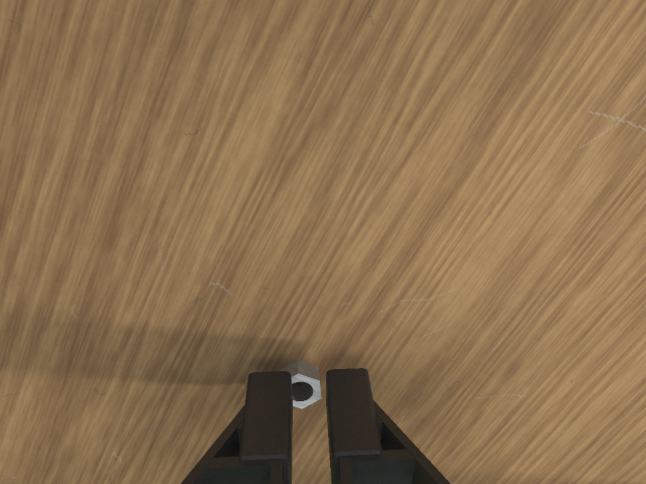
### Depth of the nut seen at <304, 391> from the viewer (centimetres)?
The range from the camera to the nut seen at <304, 391> is 11.9cm.

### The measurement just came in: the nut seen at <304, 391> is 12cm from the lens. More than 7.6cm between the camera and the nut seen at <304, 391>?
Yep.

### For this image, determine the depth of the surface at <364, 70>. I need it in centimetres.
The camera is separated from the surface at <364, 70> by 8.9cm.

